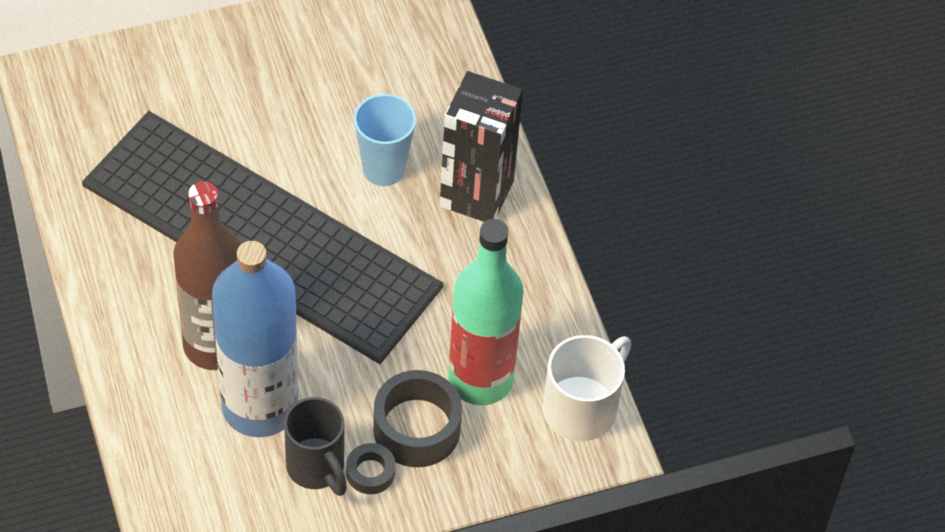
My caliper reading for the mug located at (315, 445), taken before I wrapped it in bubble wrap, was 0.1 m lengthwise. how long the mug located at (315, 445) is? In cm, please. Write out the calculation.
Physical span = 10.0 cm (as stated)
Answer: 10.0 cm
